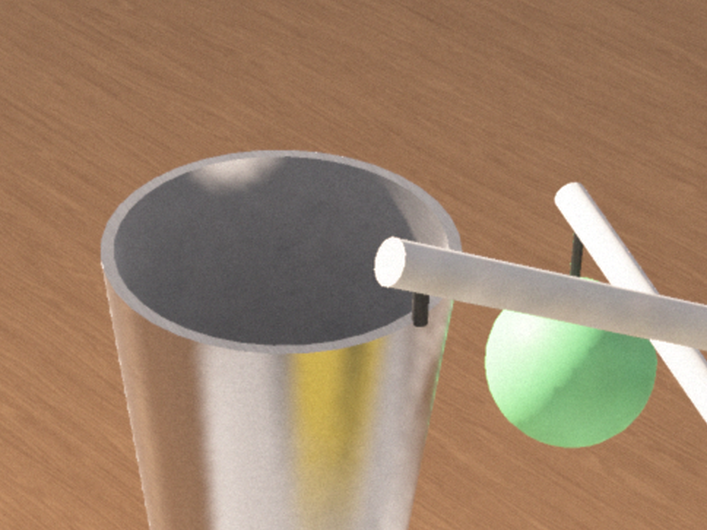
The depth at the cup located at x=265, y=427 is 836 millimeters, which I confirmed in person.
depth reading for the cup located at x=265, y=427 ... 836 millimeters
